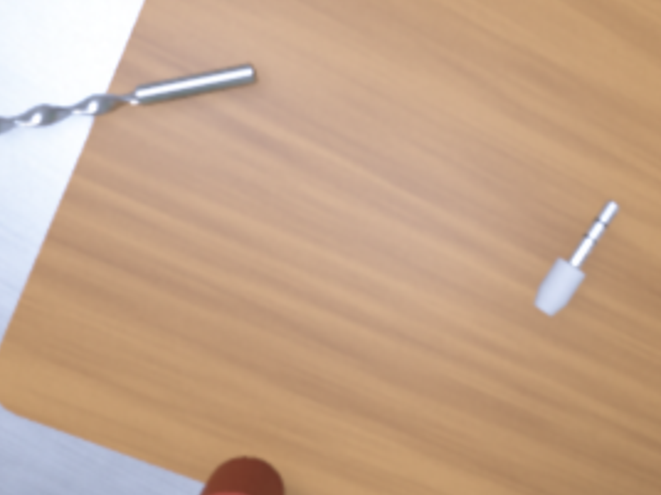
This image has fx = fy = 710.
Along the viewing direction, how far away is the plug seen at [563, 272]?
Around 26.1 centimetres
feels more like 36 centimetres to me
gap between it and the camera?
Around 26.1 centimetres
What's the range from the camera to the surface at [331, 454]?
Around 28.4 centimetres
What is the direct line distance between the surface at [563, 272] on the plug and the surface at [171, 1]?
Around 16.9 centimetres
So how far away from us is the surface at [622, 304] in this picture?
Around 27.2 centimetres
